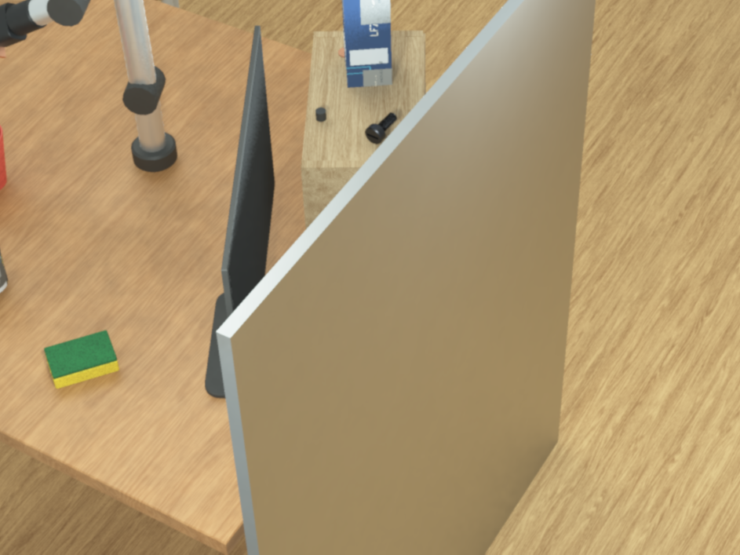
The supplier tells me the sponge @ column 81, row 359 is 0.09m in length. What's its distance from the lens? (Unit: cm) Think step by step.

Real size ≈ 9.0 cm (your figure)
Opposite edges: (50, 368), (113, 349)
Size in the image = √((113 - 50)² + (368 - 349)²) = 66 px
Focal length ≈ 1610 px
Distance = focal length · real size / size in the image = 1610 · 9.0 / 66 = 219.5 cm
